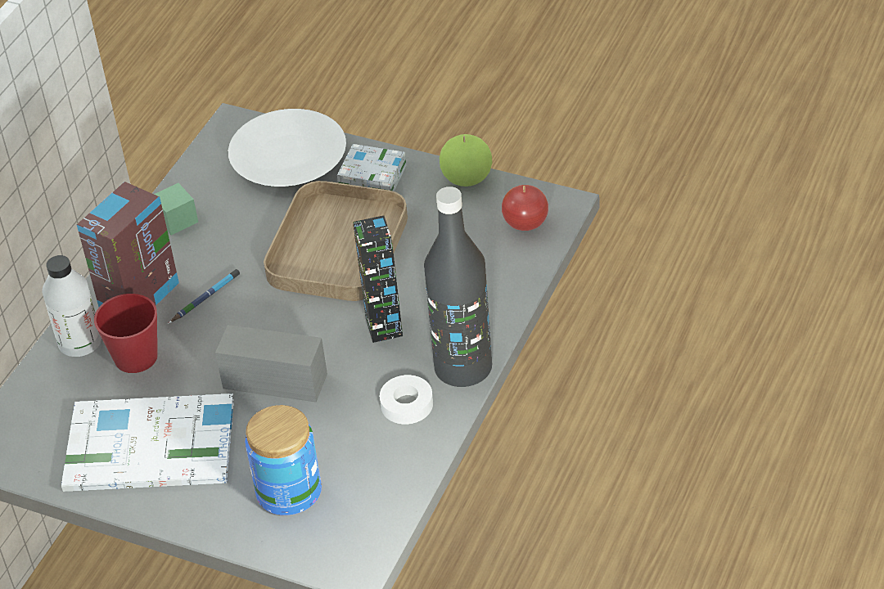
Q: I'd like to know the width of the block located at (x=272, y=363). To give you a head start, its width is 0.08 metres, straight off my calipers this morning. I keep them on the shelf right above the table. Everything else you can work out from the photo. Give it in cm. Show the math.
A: True size ≈ 8.0 cm (from the question)
No estimate is needed, so the answer is 8.0 cm.
